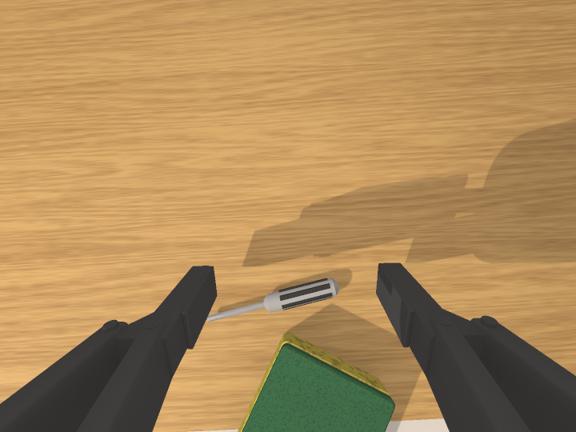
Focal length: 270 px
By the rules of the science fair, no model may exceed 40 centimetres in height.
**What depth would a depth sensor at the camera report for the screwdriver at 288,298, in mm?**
151 mm.

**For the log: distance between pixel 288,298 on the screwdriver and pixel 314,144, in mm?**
98 mm.

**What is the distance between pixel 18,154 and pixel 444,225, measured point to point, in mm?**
281 mm.

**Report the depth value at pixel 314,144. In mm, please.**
173 mm.

